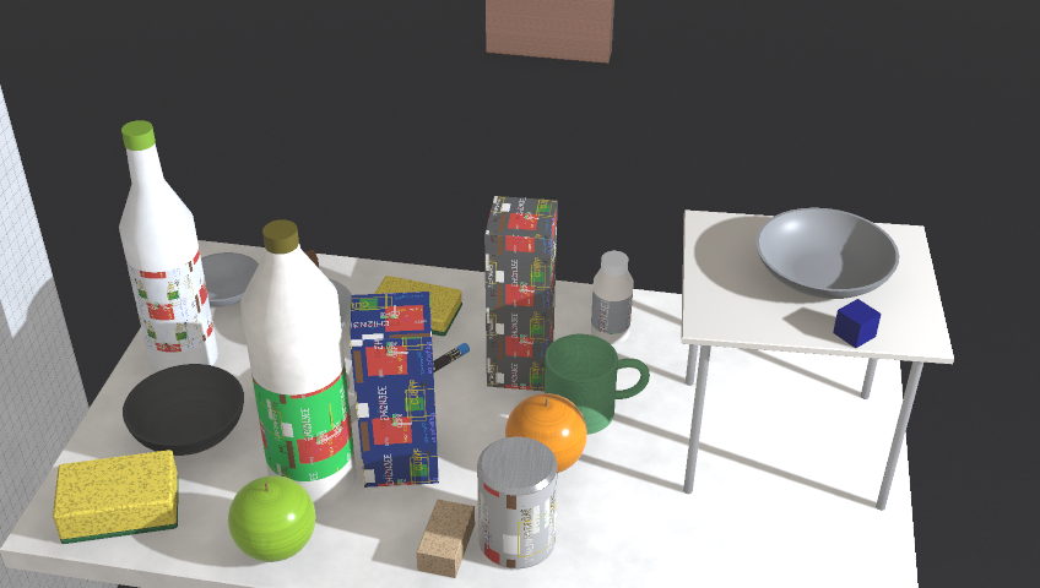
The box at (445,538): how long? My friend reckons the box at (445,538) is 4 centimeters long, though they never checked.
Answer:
Estimated 7.2 centimeters.
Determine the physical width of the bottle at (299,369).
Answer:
Around 8.4 centimeters across.
